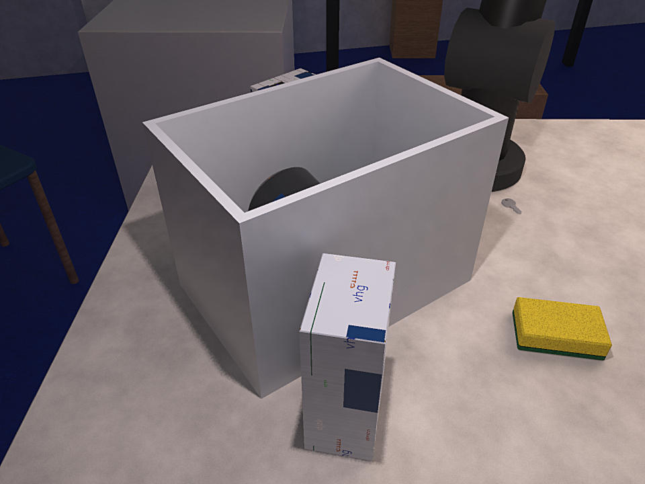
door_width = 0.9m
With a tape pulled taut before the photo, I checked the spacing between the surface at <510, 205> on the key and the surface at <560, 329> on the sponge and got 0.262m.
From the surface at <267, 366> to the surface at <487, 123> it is 0.316m.
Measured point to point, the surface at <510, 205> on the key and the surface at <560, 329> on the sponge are 0.262m apart.
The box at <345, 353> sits 0.398m from the camera.
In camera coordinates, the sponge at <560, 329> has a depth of 0.572m.
